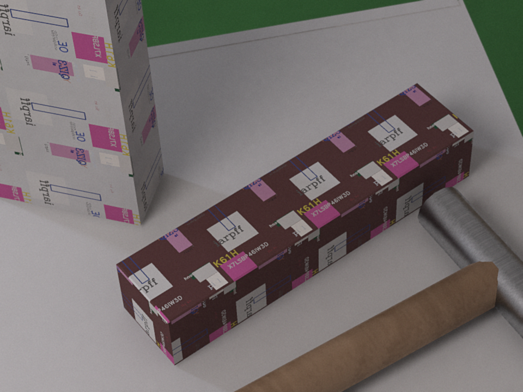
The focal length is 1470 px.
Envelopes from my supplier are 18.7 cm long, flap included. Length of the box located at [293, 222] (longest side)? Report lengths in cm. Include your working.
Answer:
Distance ≈ 77.3 cm
Opposite edges: (136, 320), (455, 115)
Apparent size = √((455 − 136)² + (320 − 115)²) = 379 px
True size = distance × apparent size ÷ focal length = 77.3 × 379 ÷ 1470 = 19.9 cm
